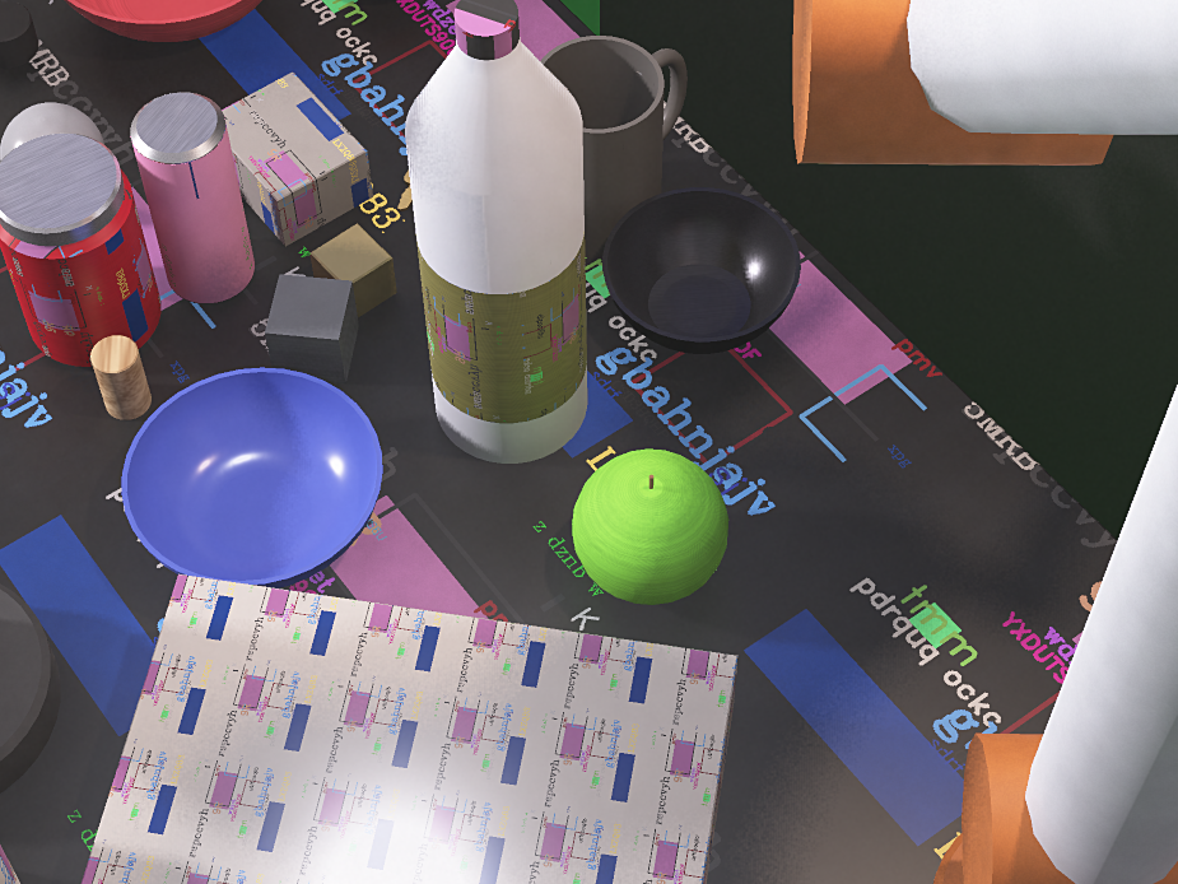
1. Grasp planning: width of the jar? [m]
0.08 m
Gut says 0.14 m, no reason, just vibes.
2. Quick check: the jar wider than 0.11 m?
No
